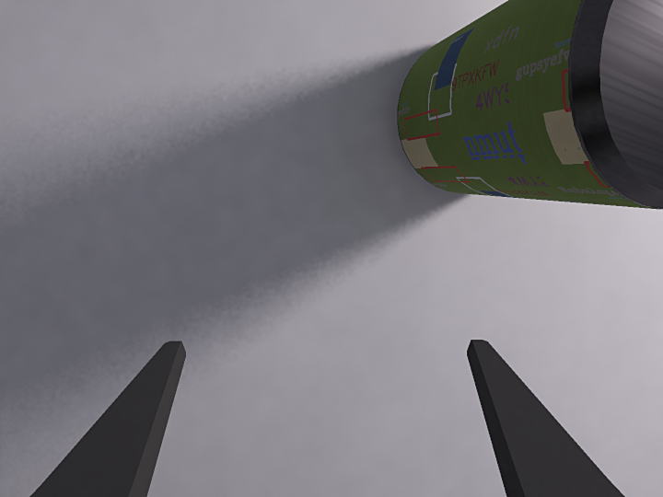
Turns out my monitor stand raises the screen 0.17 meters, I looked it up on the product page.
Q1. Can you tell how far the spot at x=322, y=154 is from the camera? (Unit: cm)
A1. 19.3 cm.

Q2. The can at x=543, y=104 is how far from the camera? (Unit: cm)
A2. 10.8 cm.

